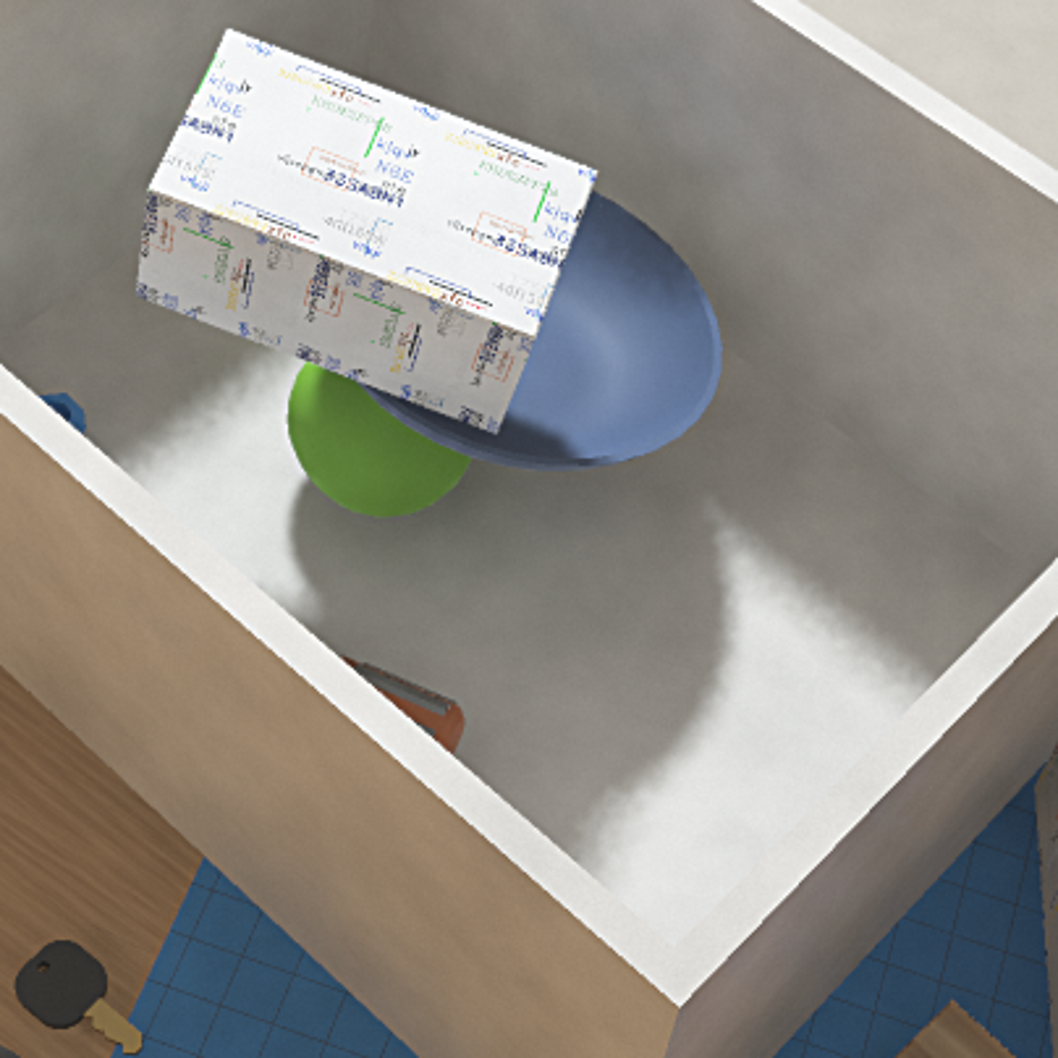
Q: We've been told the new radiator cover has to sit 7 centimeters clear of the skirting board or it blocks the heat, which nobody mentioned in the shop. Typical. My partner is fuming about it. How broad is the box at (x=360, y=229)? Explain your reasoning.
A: Distance ≈ 72.2 cm
Edges: (167, 156), (548, 303)
Size in pixels = sqrt((548 - 167)^2 + (303 - 156)^2) = 408 px
Focal length ≈ 2400 px
Physical size = distance * size in pixels / focal length = 72.2 * 408 / 2400 = 12.3 cm
